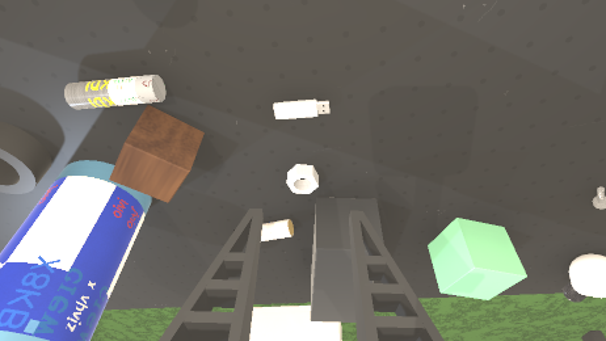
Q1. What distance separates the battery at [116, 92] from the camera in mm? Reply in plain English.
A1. It's 174 mm away.

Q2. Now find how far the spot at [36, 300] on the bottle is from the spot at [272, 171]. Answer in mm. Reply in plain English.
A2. About 146 mm, straight-line.

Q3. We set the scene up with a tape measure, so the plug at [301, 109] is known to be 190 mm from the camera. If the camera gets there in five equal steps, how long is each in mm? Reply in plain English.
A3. That comes to 38 mm.

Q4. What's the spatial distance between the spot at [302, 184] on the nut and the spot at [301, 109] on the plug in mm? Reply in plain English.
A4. Straight line: 67 mm.

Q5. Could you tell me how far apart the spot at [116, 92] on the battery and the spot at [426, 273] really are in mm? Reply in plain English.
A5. Straight line: 316 mm.

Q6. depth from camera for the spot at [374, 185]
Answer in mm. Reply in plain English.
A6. 244 mm.

